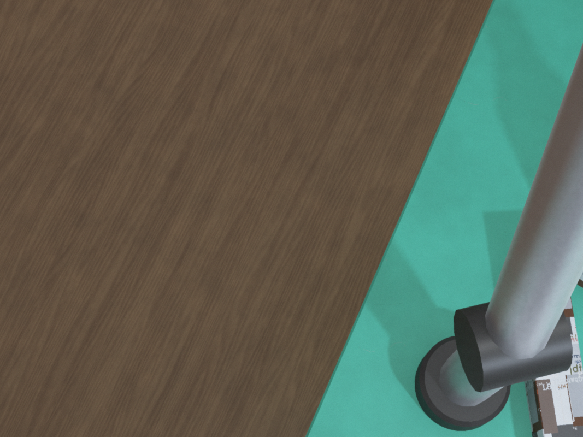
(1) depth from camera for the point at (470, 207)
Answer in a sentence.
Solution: The distance from the camera to the point at (470, 207) is 1.011 m.
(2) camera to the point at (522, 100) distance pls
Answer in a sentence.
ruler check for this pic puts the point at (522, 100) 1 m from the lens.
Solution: The range from the camera to the point at (522, 100) is 1 m.
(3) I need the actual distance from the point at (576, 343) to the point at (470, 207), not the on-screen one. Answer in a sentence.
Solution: From the point at (576, 343) to the point at (470, 207) it is 0.156 m.
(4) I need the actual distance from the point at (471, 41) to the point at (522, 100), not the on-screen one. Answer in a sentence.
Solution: Between the point at (471, 41) and the point at (522, 100), the distance is 0.967 m.
